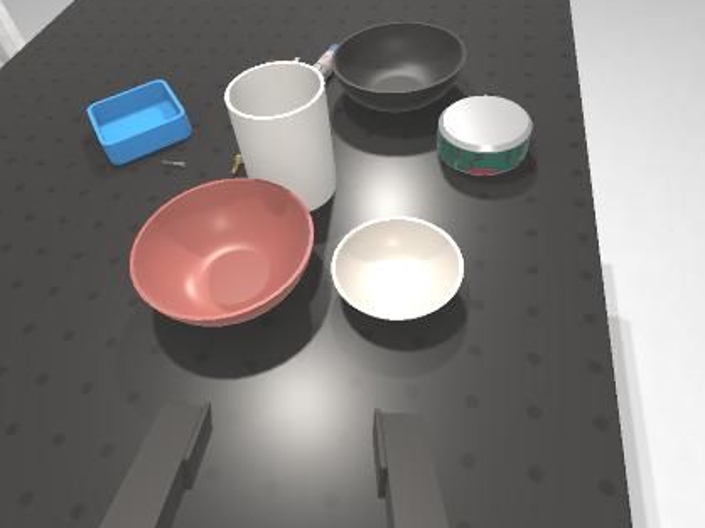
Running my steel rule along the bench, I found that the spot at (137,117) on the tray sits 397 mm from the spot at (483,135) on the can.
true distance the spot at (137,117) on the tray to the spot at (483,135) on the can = 397 mm
